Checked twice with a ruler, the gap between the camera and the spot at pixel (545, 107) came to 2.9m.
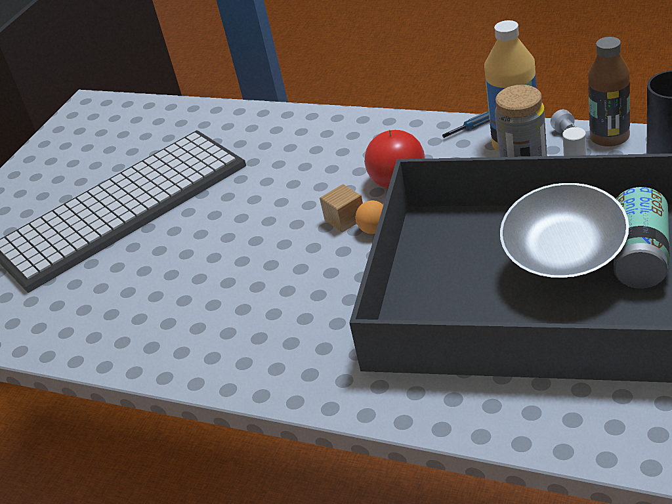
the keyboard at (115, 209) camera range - 1.5m
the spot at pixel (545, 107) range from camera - 2.9m
